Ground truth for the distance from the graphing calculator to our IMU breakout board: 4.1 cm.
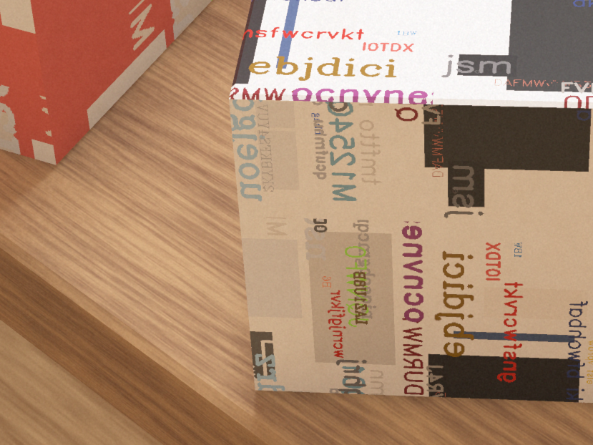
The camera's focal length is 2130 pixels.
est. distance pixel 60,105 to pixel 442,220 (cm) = 12.7
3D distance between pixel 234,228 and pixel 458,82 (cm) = 10.5
